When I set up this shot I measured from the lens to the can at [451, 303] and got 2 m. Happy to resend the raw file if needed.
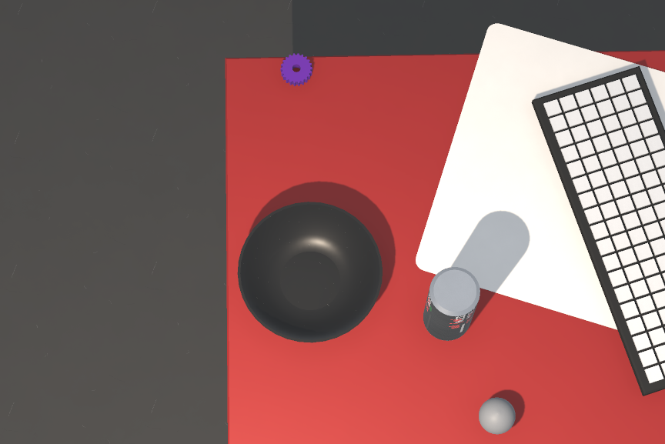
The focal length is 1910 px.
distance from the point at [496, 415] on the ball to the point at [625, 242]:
0.25 m
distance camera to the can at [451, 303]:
2 m
